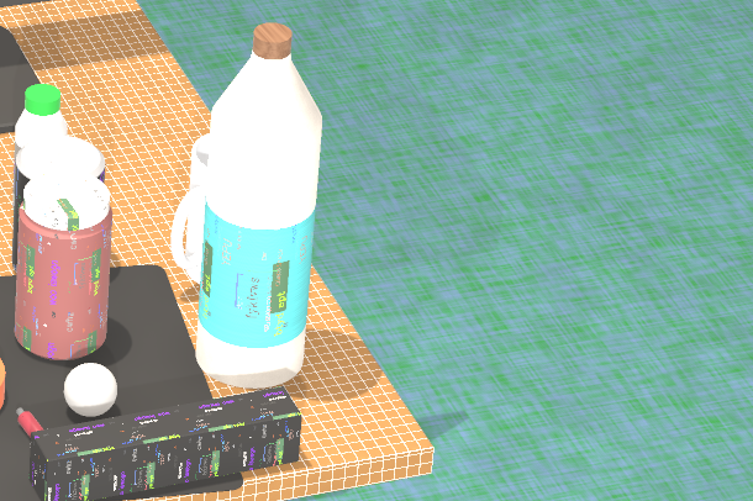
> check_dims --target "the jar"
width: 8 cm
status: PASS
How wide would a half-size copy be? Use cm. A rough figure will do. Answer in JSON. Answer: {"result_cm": 4}
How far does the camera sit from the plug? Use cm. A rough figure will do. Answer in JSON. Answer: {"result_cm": 390}
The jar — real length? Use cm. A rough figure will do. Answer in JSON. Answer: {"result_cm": 17}
